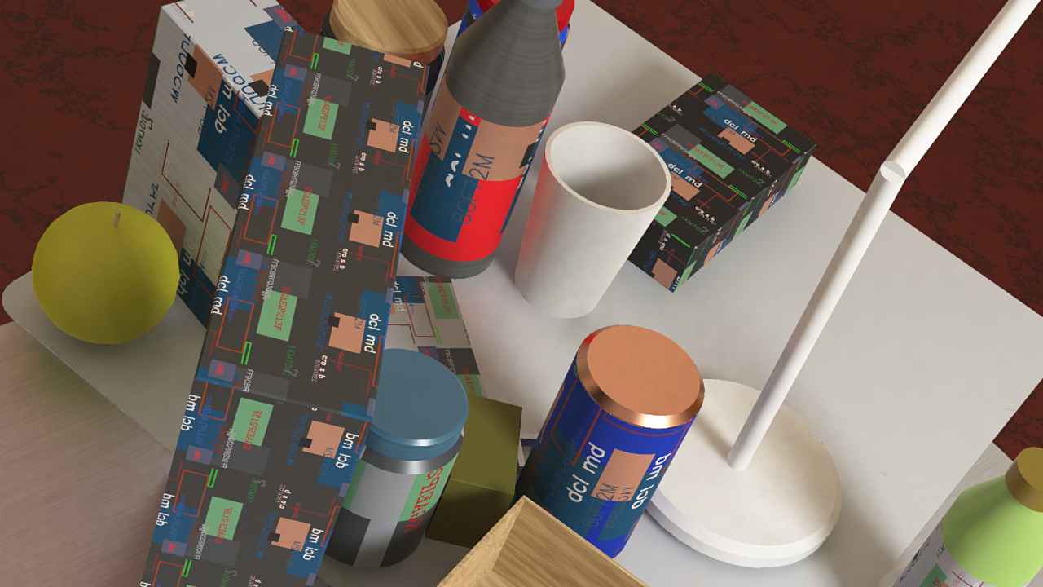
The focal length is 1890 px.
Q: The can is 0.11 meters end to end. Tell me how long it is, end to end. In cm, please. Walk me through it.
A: Actual size = 11.0 cm (your figure)
There's nothing to calculate: the length is 11.0 cm.
